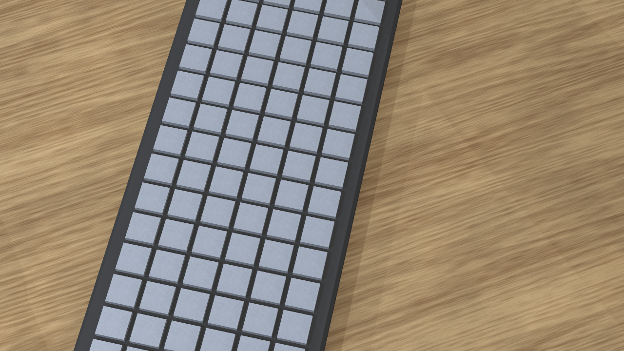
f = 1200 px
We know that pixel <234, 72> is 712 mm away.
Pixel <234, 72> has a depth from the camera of 712 mm.
